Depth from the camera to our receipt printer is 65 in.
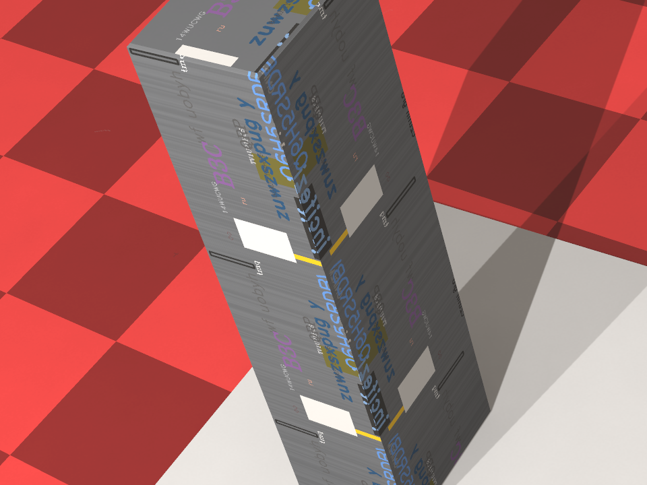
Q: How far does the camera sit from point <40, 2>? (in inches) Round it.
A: 31 in
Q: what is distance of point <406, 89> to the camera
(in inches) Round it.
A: 28 in
